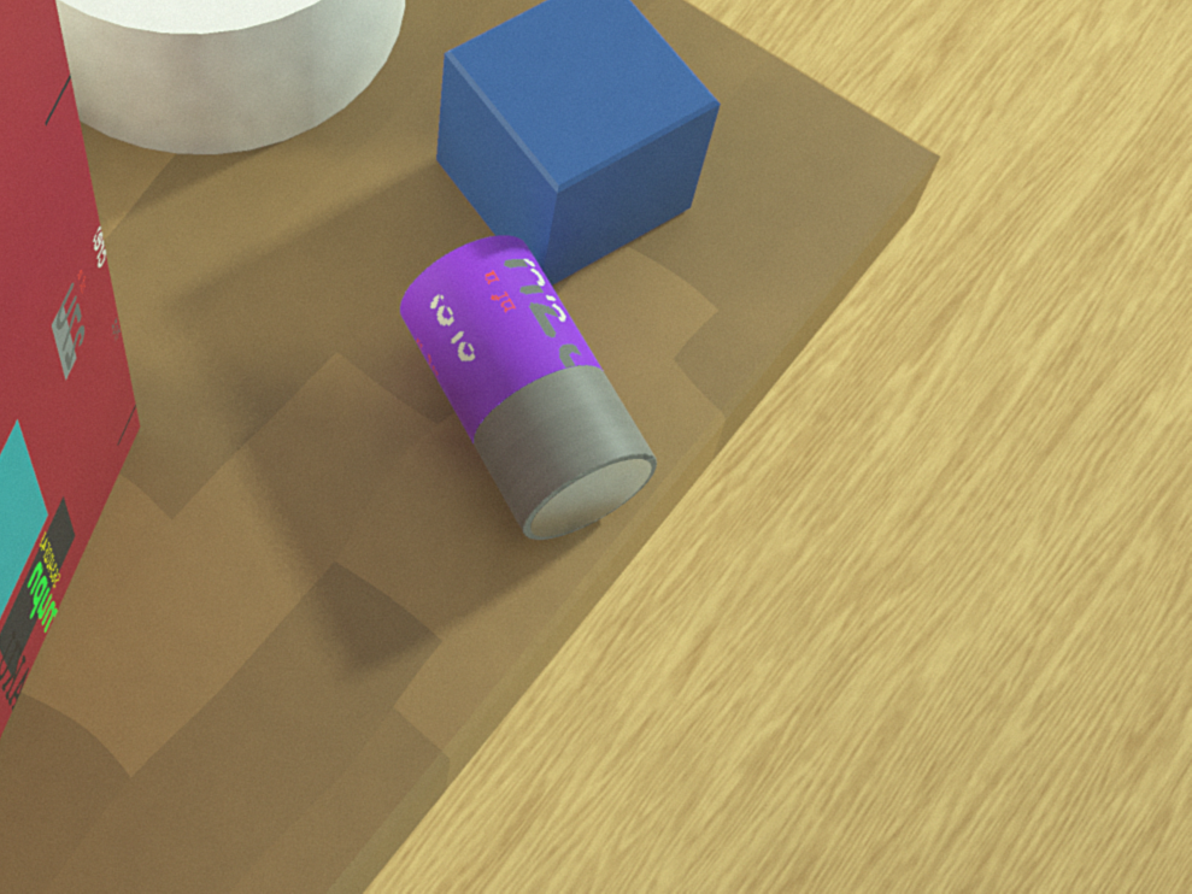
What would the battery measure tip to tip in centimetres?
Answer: 6.7 cm
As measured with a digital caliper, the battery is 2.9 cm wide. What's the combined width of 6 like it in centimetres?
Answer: 17.4 cm
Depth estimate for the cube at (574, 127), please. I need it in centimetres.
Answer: 40.5 cm
